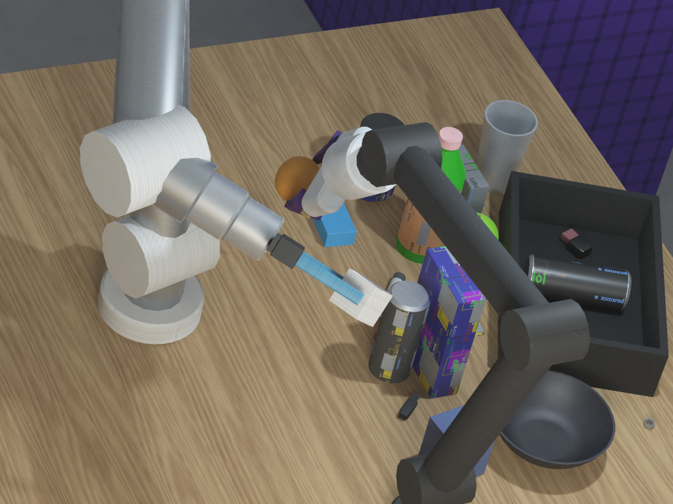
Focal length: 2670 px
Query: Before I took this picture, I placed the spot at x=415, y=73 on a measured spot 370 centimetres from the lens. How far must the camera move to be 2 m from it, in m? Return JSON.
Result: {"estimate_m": 1.7}
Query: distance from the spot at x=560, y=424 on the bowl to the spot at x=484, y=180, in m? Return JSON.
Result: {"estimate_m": 0.37}
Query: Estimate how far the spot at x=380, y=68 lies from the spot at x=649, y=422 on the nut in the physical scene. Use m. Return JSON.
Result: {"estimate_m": 0.7}
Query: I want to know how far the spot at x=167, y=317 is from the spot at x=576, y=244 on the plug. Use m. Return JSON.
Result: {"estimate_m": 0.58}
